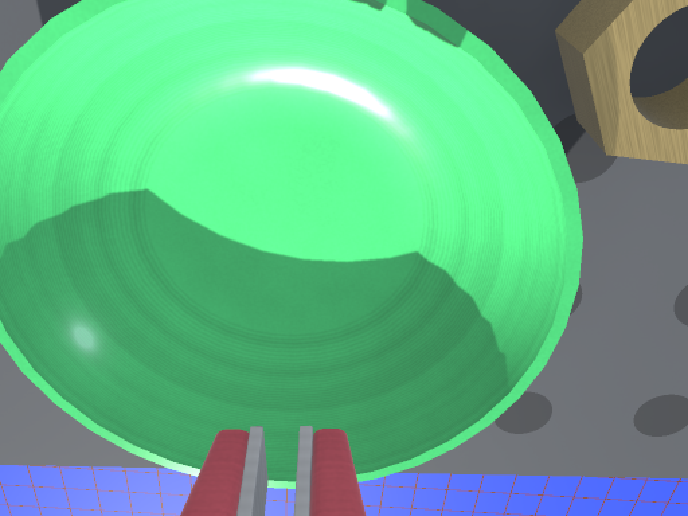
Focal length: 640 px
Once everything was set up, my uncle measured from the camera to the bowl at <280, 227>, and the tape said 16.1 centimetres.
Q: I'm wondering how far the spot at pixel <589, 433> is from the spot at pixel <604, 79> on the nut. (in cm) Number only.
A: 12.4
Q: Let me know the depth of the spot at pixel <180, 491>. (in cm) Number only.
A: 22.4
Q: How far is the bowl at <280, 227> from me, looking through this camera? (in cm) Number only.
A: 16.1
